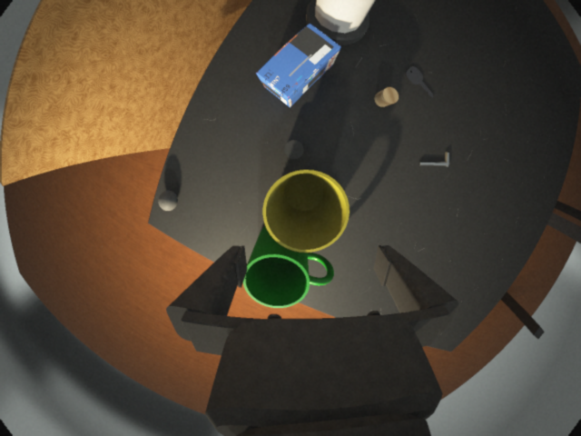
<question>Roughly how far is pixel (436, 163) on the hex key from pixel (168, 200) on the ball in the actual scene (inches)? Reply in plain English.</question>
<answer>I get 16.3 inches.</answer>
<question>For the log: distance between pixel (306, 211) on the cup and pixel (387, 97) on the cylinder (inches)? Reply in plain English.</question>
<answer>roughly 7.6 inches</answer>
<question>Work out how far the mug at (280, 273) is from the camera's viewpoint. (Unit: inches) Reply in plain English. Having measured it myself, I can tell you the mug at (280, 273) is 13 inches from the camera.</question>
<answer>13 inches.</answer>
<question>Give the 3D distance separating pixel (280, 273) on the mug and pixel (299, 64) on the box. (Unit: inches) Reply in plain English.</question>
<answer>Straight line: 11.3 inches.</answer>
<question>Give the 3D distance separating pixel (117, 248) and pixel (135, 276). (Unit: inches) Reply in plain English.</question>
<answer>I get 12 inches.</answer>
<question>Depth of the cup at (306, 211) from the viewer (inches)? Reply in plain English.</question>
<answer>Depth: 12.7 inches.</answer>
